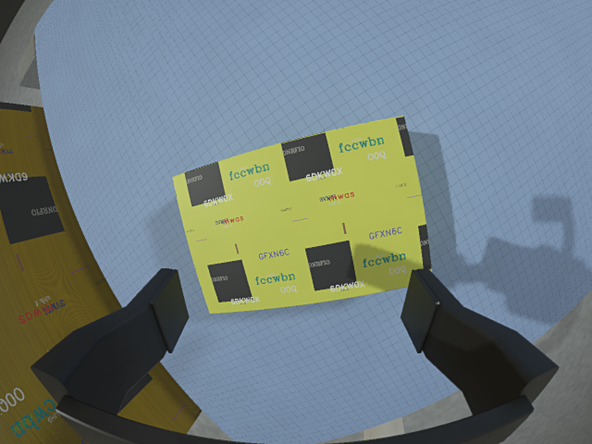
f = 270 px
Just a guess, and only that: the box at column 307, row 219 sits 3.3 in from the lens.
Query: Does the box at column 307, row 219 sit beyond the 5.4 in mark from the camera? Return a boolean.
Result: true
